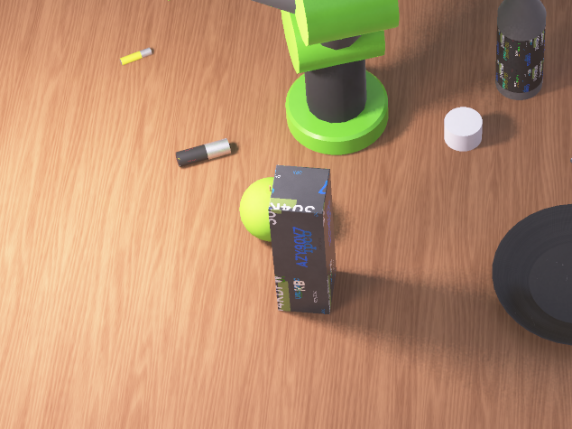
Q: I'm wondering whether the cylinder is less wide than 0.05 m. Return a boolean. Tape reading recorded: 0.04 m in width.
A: True
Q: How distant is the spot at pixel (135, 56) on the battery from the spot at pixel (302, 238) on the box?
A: 0.42 m
